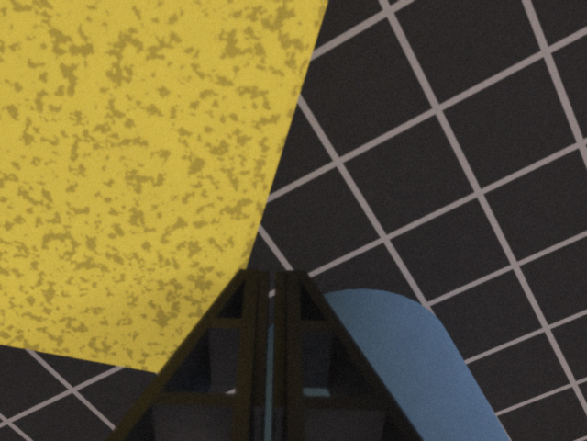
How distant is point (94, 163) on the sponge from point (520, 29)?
0.093 m

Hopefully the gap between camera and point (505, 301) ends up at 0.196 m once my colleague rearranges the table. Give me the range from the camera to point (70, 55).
0.103 m

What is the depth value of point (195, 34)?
0.102 m

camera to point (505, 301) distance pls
0.183 m

